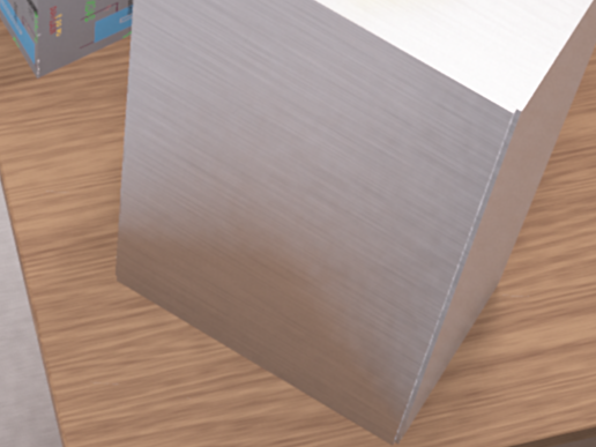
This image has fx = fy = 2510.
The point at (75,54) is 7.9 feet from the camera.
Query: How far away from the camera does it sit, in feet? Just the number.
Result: 7.9
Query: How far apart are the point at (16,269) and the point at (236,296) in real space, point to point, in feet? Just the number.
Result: 3.8
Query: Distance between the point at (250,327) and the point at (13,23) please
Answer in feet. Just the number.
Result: 1.3
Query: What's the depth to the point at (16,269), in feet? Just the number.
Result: 10.9
